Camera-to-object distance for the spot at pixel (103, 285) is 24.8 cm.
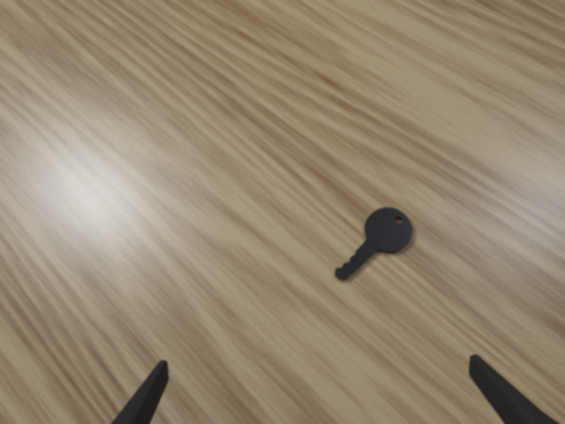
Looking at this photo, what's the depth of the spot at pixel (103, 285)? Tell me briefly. Based on your figure, 24.8 cm.
